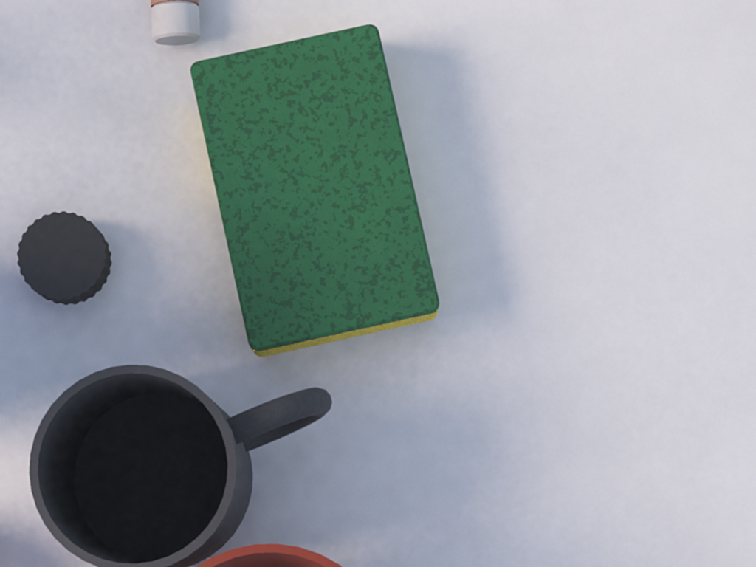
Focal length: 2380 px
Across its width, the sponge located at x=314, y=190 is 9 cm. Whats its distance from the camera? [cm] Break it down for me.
True span = 9.0 cm (as stated)
Edges: (220, 211), (409, 170)
Span in the image = √((409 − 220)² + (211 − 170)²) = 193 px
Depth = focal length × true span ÷ span in the image = 2380 × 9.0 ÷ 193 = 111.0 cm
